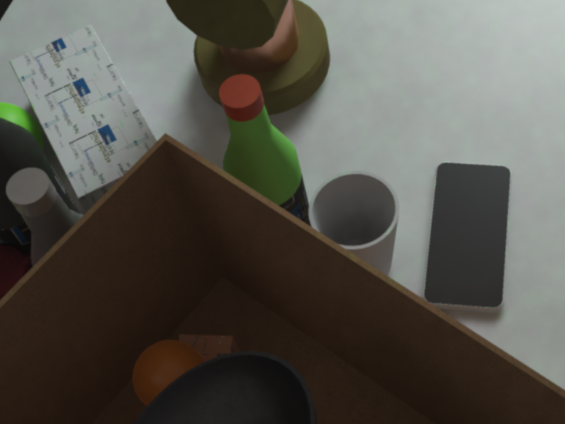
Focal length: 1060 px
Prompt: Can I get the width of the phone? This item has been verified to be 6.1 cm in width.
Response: 6.1 cm

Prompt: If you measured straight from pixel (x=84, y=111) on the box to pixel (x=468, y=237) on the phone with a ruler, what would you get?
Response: 31.5 cm

